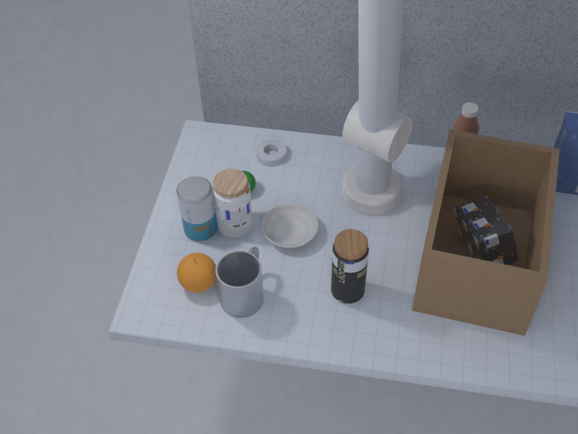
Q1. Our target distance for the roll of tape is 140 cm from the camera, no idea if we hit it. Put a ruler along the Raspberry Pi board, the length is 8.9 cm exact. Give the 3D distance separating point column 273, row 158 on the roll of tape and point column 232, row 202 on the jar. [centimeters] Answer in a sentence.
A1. As the crow flies, point column 273, row 158 on the roll of tape to point column 232, row 202 on the jar is 23 cm.

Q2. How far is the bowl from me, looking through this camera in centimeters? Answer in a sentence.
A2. The camera depth at the bowl is 154 cm.

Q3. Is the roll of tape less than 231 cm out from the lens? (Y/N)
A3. Y

